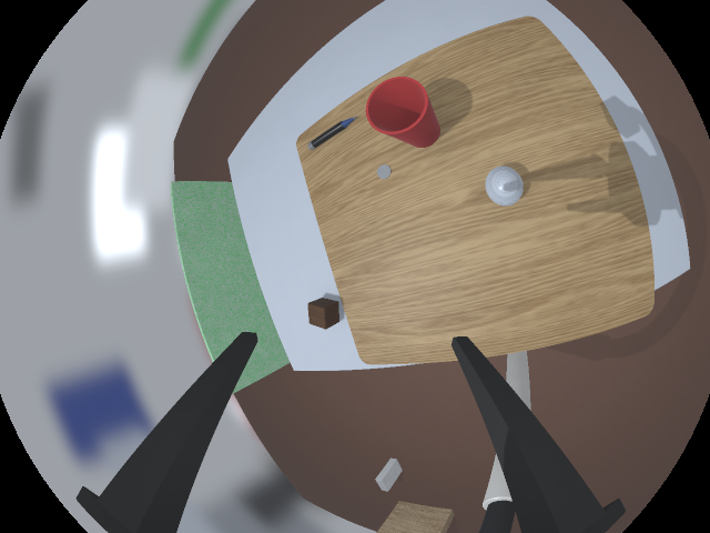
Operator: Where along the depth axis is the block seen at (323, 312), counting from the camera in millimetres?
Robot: 361 mm
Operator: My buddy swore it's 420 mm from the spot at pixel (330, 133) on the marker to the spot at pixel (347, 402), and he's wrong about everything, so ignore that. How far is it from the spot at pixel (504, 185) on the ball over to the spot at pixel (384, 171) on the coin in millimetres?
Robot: 162 mm
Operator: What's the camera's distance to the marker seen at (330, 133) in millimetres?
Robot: 325 mm
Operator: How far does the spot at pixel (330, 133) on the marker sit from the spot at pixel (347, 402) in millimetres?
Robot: 1995 mm
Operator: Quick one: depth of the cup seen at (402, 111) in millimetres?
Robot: 240 mm
